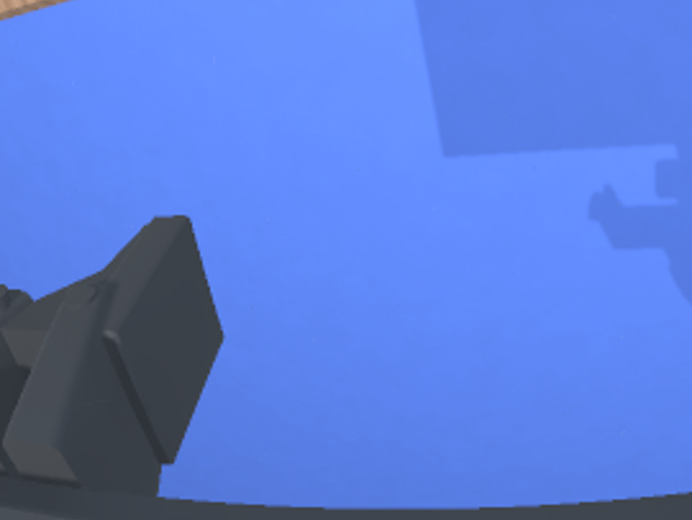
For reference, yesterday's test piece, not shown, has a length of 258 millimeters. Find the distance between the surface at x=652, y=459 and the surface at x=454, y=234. About 786 millimeters
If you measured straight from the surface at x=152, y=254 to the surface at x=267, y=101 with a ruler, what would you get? About 1077 millimeters
